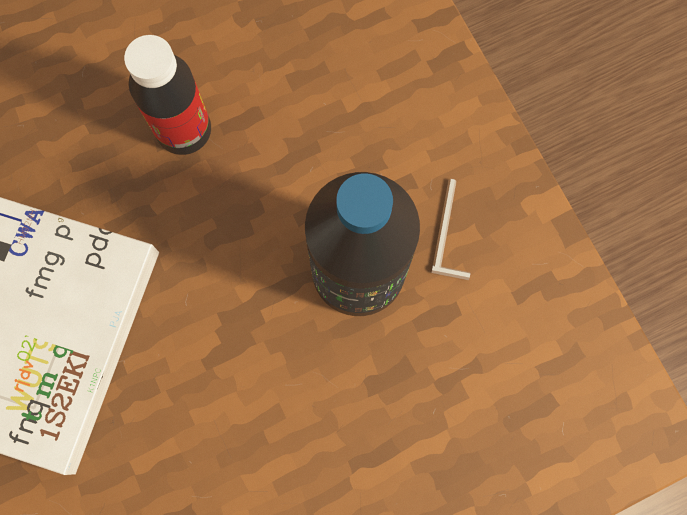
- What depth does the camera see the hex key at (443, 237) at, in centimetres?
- 60.8 cm.
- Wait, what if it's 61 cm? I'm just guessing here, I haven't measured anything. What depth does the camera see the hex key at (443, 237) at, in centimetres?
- 60.8 cm.
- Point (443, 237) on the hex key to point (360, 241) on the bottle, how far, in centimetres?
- 16.1 cm.
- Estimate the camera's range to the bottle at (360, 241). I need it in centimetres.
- 46.1 cm.
